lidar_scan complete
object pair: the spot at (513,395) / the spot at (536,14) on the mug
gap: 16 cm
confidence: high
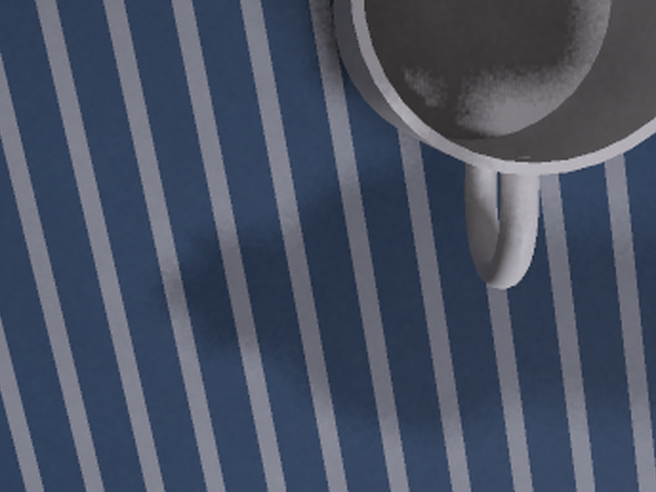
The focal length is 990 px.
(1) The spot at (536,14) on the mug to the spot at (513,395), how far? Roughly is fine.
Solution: 16 cm
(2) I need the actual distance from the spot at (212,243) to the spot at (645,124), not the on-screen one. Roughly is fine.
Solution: 19 cm
